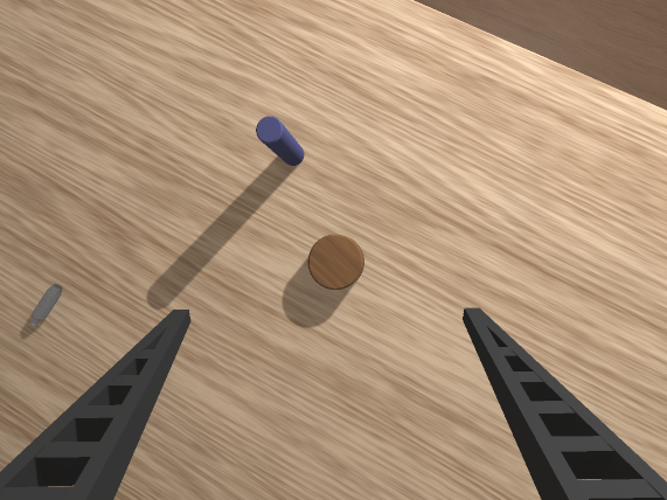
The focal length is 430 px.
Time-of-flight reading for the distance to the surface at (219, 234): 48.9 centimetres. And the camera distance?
48.9 centimetres.

